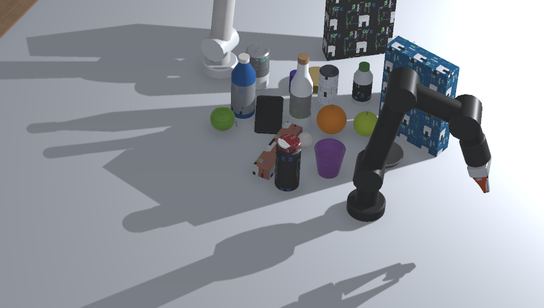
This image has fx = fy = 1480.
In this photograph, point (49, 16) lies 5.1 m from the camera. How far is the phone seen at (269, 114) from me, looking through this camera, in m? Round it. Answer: 4.7 m.
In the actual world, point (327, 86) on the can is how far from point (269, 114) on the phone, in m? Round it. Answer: I get 0.2 m.
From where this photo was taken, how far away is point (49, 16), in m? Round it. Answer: The camera is 5.1 m from point (49, 16).
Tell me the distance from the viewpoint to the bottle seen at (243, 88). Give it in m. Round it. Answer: 4.6 m from the camera.
